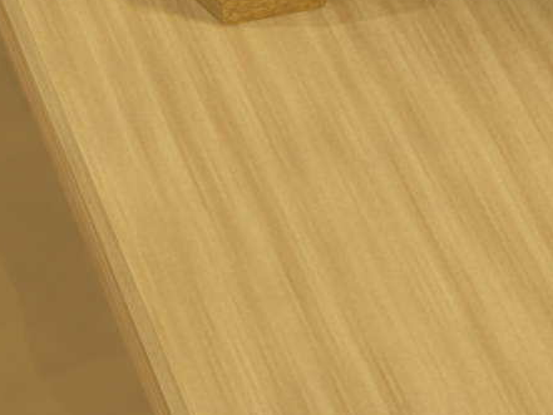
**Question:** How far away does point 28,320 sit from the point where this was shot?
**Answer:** 114.1 cm

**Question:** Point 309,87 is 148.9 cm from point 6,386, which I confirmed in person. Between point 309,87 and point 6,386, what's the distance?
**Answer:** 148.9 cm

